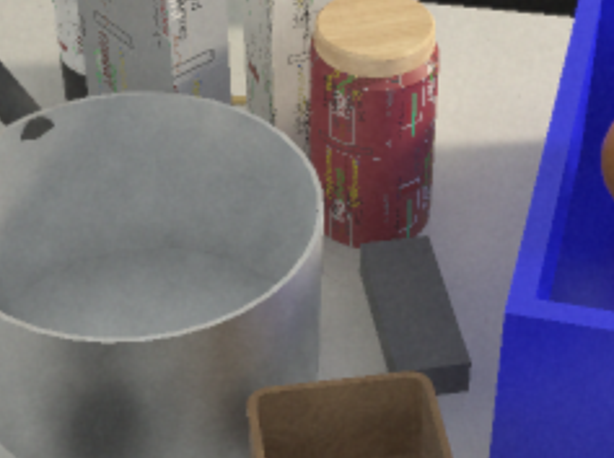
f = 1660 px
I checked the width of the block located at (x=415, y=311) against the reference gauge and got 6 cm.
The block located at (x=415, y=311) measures 6 cm across.
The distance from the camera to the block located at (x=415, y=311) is 121 cm.
